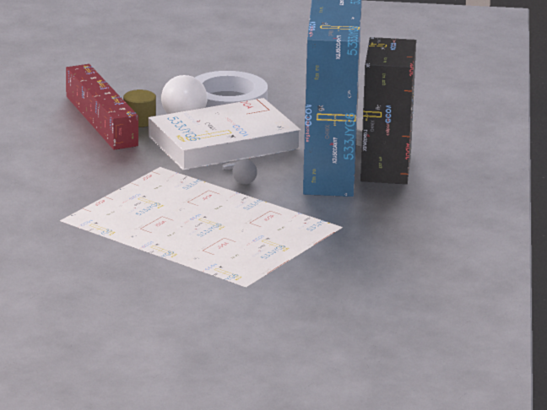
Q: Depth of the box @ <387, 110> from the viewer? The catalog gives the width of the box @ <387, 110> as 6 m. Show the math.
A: 6 m can't be right, so I'll go by the picture.
Physical size ≈ 6.4 cm
Edges: (363, 109), (412, 111)
Size in the image = sqrt((412 - 363)^2 + (111 - 109)^2) = 49 px
Focal length ≈ 2430 px
Distance from the camera = focal length * physical size / size in the image = 2430 * 6.4 / 49 = 317.4 cm
